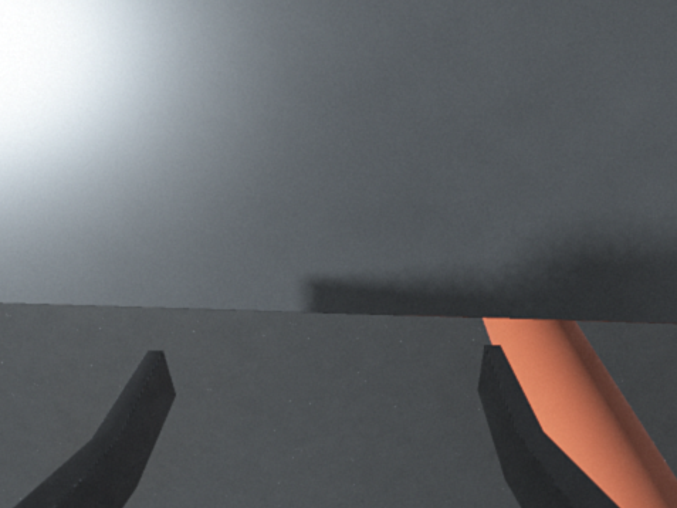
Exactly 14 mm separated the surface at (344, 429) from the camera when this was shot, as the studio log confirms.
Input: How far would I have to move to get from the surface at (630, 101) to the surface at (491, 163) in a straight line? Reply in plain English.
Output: approx 44 mm
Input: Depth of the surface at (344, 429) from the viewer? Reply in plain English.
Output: That 14 mm doesn't fit this picture. I'd estimate 1259 mm.
